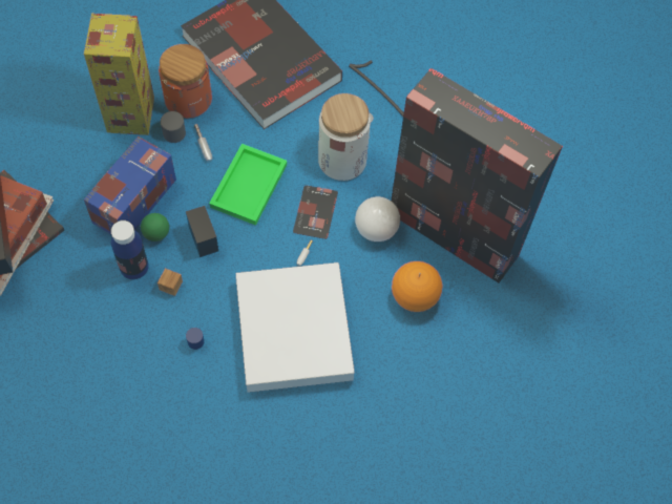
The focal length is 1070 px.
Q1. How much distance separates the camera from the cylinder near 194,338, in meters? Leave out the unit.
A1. 1.52

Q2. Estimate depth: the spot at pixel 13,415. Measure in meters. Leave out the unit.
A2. 1.49

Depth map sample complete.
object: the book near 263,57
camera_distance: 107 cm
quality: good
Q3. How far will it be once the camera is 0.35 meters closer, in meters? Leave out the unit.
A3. 0.72

